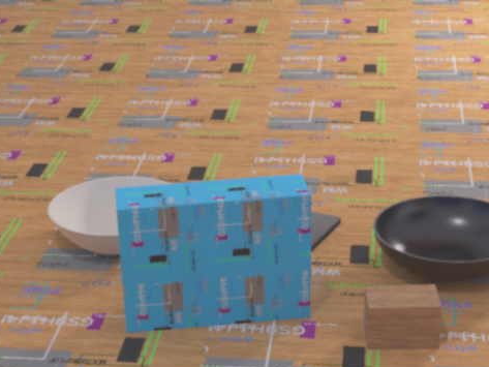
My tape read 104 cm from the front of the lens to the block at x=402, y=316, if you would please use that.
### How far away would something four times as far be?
416 cm.

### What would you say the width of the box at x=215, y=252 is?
Around 18 cm.

